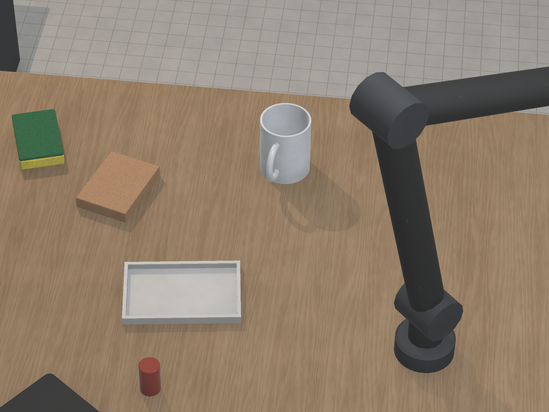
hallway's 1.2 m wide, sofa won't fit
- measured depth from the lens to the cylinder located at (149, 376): 2.46 m
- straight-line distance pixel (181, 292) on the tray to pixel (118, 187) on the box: 0.23 m
